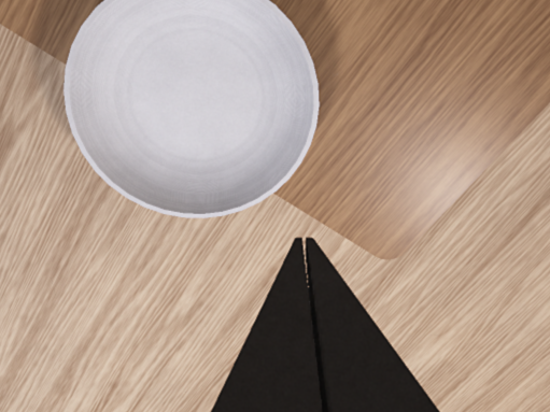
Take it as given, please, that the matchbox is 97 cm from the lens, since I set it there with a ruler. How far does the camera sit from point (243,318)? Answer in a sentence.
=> Relative to the camera, point (243,318) sits at a depth of 37.9 cm.
